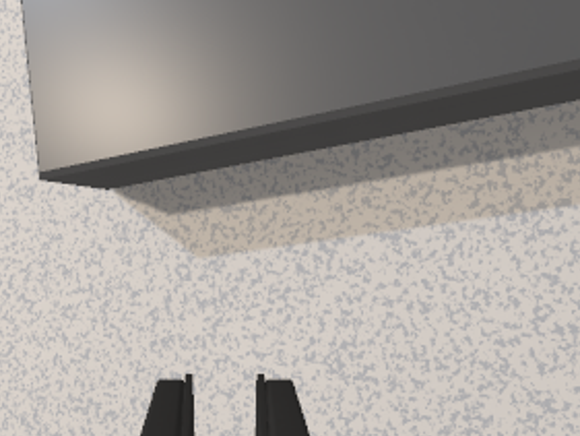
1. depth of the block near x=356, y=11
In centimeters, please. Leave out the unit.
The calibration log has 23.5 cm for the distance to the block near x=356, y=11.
23.5
